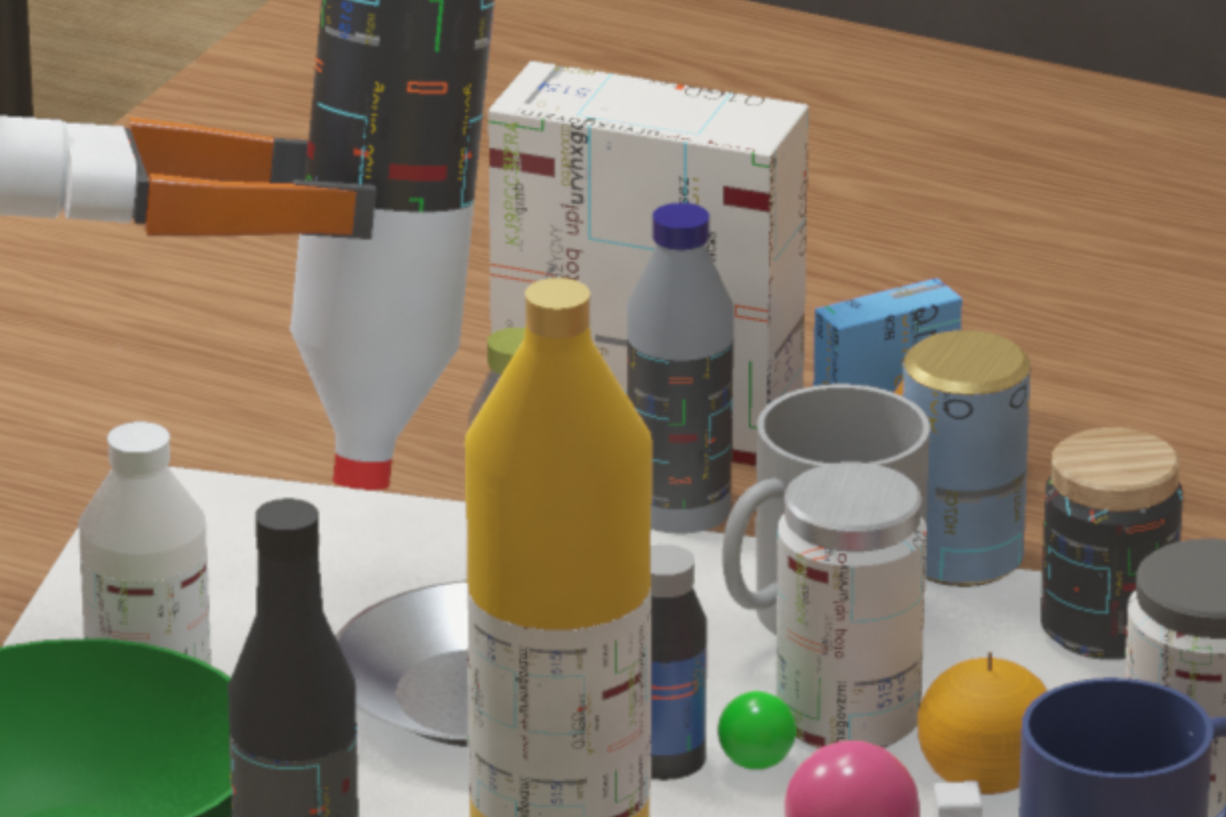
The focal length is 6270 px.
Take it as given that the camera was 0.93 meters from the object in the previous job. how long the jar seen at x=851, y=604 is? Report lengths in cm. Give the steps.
Depth: about 313.3 cm
Edges: (851, 464), (851, 740)
Size in the image = 740 - 464 = 276 px
Physical size = depth * size in the image / focal length = 313.3 * 276 / 6270 = 13.8 cm
